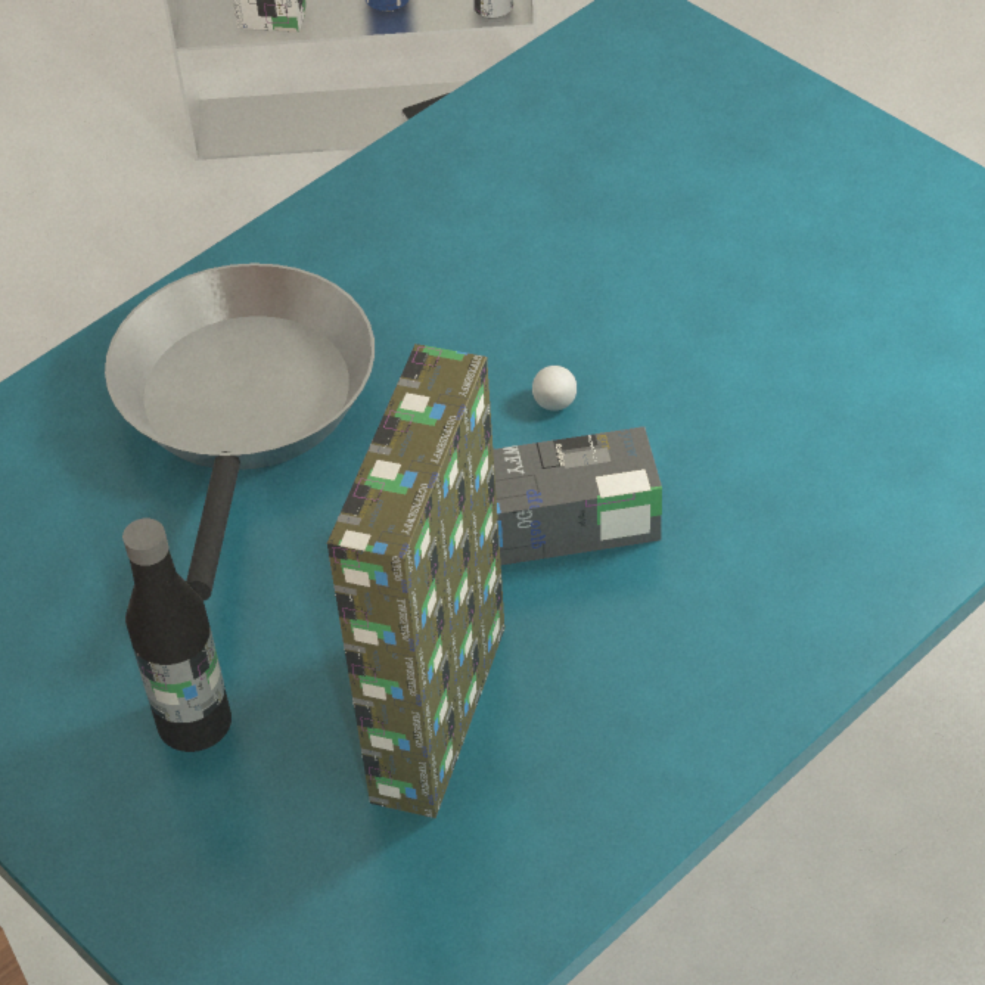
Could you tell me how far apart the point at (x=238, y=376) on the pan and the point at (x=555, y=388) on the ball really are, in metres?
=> I get 0.29 m.
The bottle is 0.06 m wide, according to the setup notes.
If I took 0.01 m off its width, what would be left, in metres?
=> Going by the figure you gave, it's 0.05 m.
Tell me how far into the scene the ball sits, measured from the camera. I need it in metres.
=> 1.95 m.
